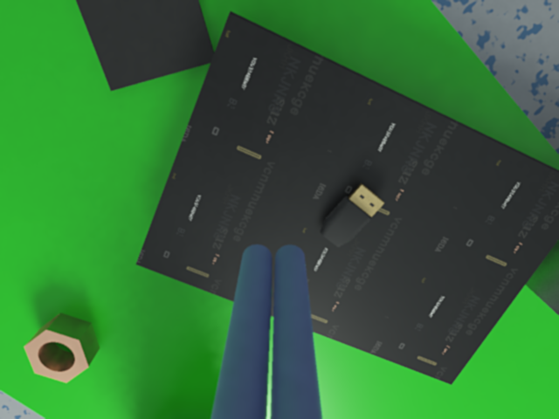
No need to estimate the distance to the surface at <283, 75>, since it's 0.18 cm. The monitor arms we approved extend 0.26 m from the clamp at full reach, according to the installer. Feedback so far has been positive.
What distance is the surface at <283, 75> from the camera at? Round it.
About 0.18 m, going by the photo. Is 0.18 cm a typo?
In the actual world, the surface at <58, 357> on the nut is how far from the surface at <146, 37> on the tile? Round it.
0.19 m
